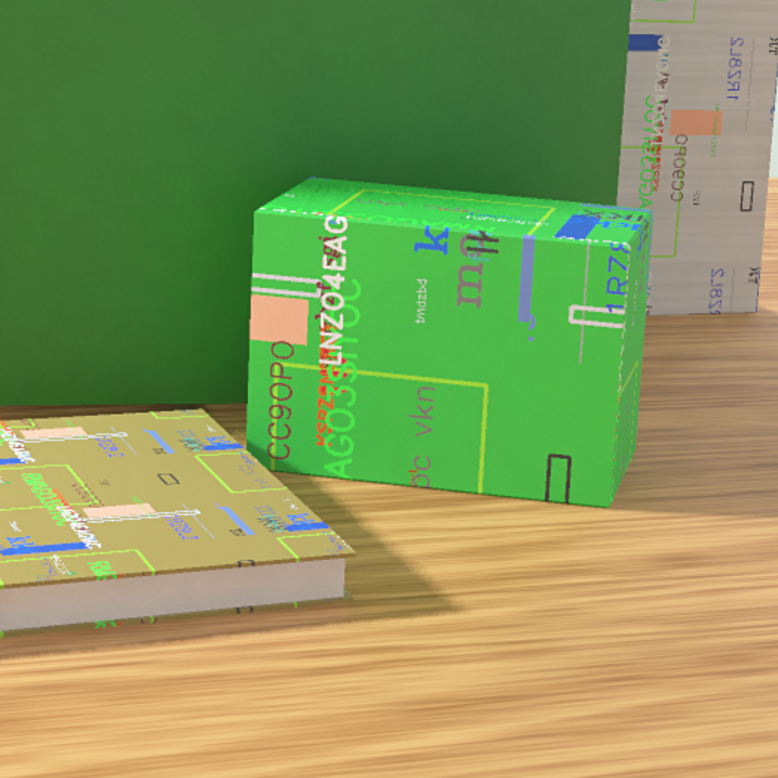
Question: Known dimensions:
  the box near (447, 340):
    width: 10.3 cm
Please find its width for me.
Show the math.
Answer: True size = 10.3 cm (given)
Answer: 10.3 cm
